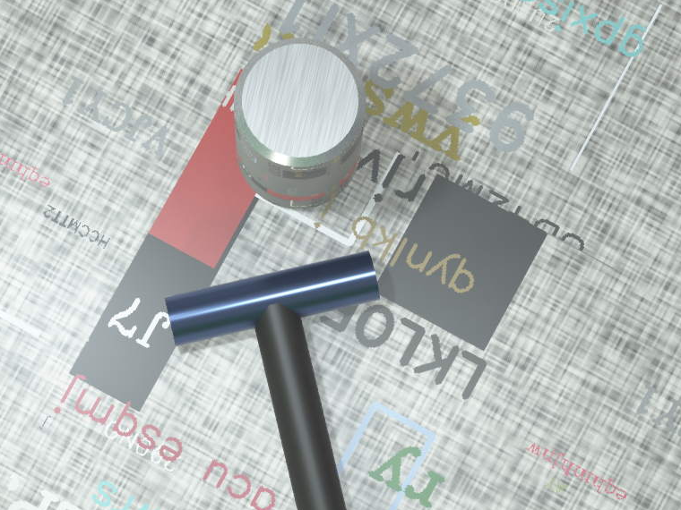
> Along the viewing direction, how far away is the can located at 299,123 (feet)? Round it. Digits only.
5
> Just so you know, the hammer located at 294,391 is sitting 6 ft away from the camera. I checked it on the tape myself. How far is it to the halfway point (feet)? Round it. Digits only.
3
